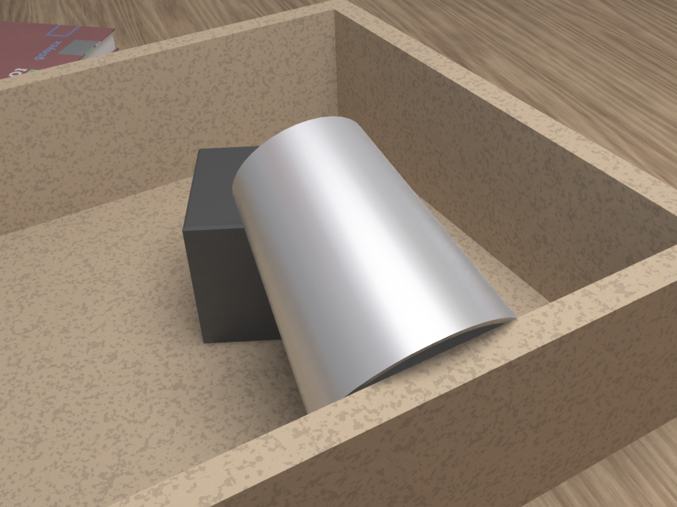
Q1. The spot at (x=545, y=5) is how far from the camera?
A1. 61.3 centimetres

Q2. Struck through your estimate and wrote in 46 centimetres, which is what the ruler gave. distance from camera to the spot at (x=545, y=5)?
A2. 46 centimetres

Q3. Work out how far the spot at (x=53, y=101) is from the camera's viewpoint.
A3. 27.5 centimetres

